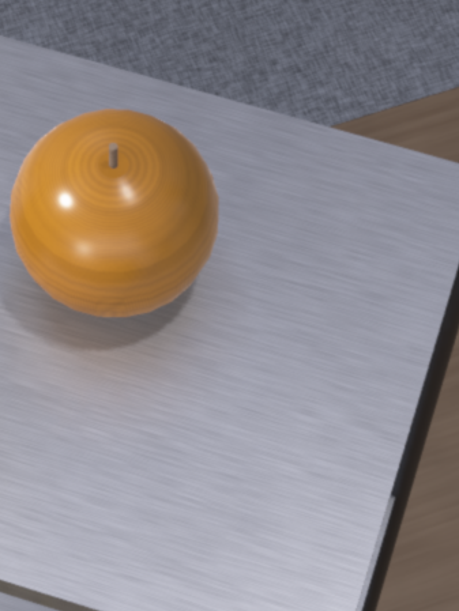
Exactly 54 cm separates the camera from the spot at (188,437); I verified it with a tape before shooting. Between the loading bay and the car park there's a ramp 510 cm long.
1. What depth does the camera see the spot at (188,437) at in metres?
0.54 m
